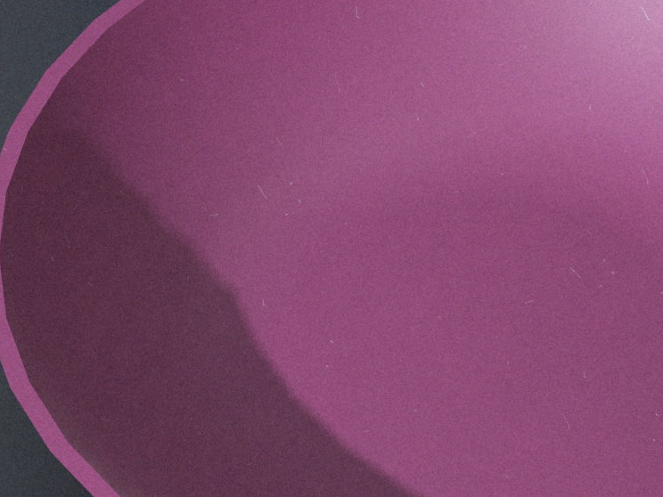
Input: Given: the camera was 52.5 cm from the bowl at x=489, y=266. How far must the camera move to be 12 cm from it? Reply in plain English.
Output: It works out to 40.5 cm.
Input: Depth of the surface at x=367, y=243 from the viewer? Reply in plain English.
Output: That's 52.8 cm.
